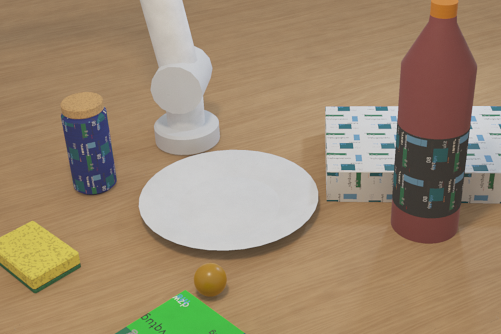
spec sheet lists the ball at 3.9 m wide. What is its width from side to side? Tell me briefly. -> I think there's been a mix-up: it looks like 3.9cm, not 3.9 m.
